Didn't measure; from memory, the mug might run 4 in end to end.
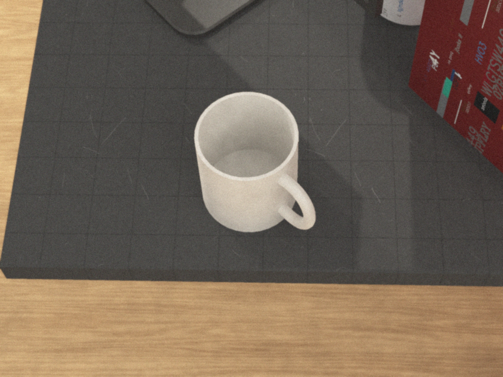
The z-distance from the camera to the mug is 35 in.
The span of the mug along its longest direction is 5 in.
